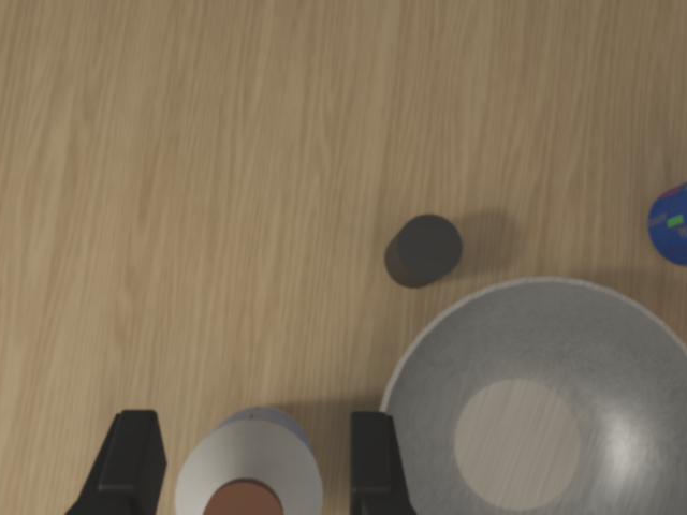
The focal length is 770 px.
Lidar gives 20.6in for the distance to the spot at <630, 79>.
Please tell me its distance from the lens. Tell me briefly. It's 20.6in away.
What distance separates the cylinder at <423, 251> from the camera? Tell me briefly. That's 17.3in.
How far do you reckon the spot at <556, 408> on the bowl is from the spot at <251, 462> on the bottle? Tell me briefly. 9.6in
